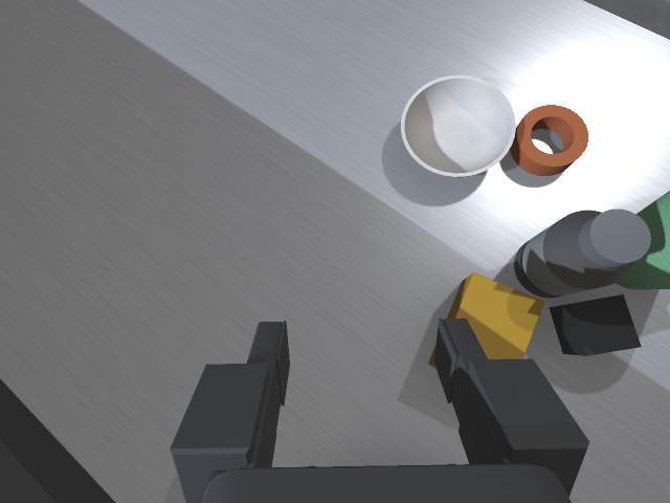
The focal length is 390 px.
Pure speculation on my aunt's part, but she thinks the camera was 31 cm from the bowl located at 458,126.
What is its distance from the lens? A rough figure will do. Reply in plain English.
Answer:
Roughly 33 cm.
